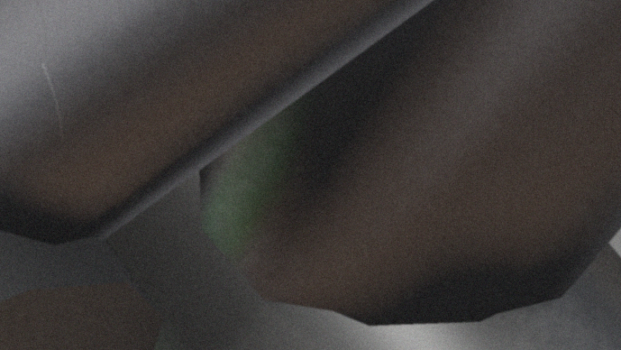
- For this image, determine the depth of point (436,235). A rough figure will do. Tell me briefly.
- Approximately 0.3 metres.
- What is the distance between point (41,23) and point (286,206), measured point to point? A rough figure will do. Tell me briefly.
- Roughly 0.09 metres in a straight line.
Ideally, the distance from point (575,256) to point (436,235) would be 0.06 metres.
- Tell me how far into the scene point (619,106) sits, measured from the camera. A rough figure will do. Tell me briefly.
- Looks like 0.28 metres.
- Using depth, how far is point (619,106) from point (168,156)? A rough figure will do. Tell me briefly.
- About 0.07 metres apart.
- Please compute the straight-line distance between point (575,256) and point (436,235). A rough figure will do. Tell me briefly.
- roughly 0.03 metres
